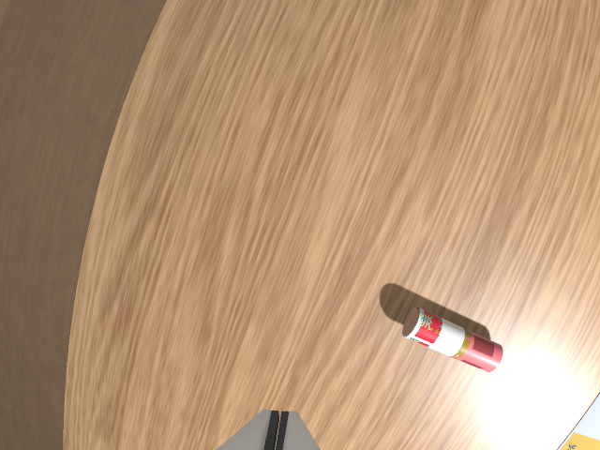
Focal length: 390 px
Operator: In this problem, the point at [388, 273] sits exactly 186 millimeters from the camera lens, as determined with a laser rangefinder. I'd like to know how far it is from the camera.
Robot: From what you told me, 186 millimeters.
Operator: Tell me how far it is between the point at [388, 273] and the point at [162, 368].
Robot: 138 millimeters
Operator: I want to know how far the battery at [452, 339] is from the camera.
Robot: That's 172 millimeters.
